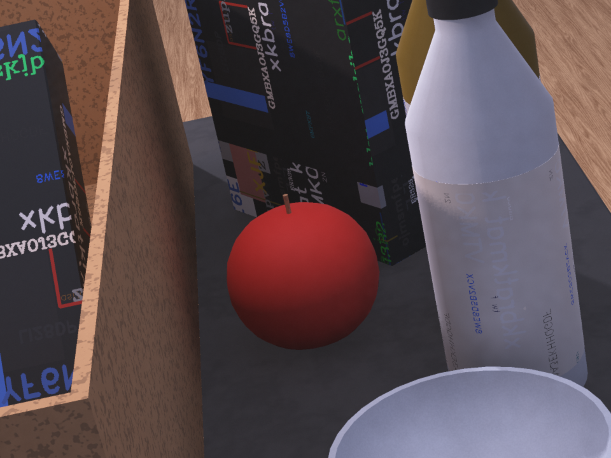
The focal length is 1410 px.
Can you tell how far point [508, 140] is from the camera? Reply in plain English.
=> The depth of point [508, 140] is 23 in.
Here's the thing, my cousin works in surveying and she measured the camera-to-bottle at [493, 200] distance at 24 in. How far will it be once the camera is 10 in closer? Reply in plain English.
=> That comes to 14 in.
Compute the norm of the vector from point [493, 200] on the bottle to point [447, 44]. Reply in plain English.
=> Measured point to point, point [493, 200] on the bottle and point [447, 44] are 3 in apart.
